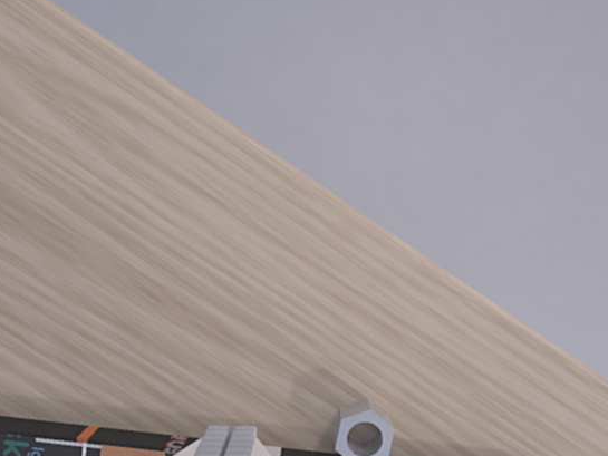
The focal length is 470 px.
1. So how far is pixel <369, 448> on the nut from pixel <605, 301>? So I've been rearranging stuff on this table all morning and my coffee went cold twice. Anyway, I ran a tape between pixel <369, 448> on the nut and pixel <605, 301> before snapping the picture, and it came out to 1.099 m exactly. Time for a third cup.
1.099 m.
